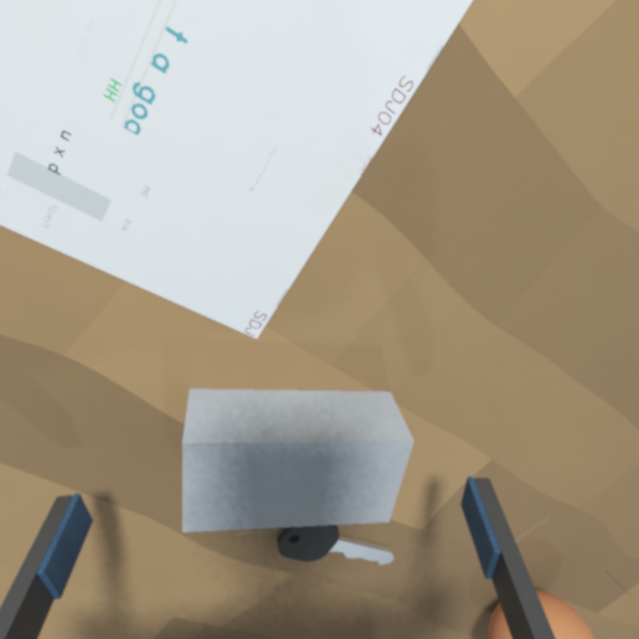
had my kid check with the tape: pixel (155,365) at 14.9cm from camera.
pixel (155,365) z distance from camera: 14.9cm
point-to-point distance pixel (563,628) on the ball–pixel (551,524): 4.7cm
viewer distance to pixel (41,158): 11.5cm
